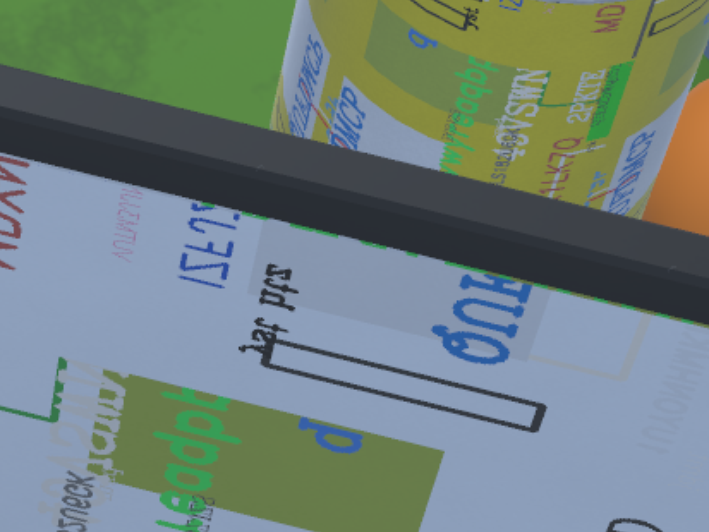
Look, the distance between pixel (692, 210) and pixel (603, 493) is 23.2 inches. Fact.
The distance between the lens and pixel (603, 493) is 27.6 inches.
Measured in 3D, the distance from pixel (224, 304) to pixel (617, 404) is 2.7 inches.
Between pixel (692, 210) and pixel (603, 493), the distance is 23.2 inches.
